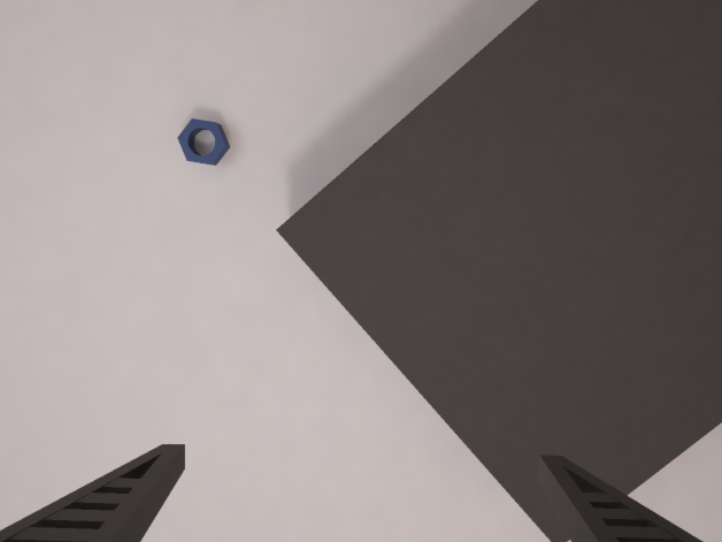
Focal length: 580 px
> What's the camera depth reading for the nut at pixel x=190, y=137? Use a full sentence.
The distance from the camera to the nut at pixel x=190, y=137 is 35.8 cm.
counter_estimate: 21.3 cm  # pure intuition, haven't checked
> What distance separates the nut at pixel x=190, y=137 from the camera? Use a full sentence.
The camera sees the nut at pixel x=190, y=137 at a depth of 35.8 cm.
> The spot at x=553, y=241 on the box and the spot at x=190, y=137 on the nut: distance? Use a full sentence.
From the spot at x=553, y=241 on the box to the spot at x=190, y=137 on the nut it is 22.3 cm.
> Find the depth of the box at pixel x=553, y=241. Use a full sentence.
The camera depth at the box at pixel x=553, y=241 is 31.6 cm.
